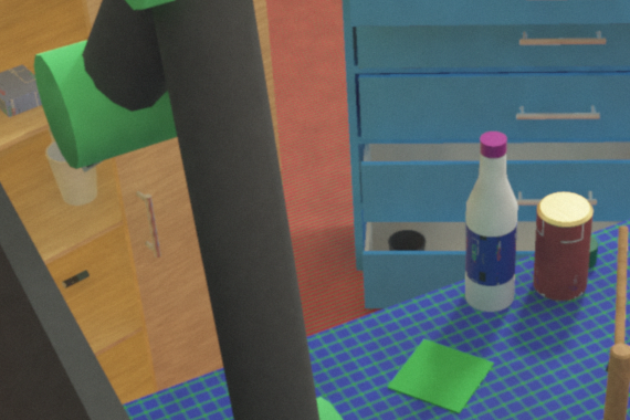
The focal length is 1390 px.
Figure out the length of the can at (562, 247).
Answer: About 0.13 m.
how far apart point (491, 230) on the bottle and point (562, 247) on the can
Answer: About 0.09 m.
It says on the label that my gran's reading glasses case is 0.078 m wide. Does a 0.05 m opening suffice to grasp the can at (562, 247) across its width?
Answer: No.
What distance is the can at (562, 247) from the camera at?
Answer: About 1.64 m.
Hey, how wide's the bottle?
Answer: About 0.06 m.
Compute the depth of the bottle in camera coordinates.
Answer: About 1.61 m.
